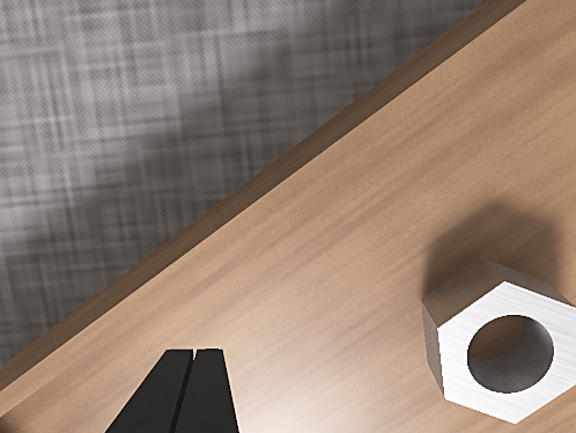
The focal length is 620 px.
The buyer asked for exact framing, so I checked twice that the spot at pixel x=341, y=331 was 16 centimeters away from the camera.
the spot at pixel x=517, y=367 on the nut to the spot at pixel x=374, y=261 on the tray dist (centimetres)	4.3
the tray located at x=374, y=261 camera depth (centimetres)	15.5
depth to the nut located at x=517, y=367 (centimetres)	15.5
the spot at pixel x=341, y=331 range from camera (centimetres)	16
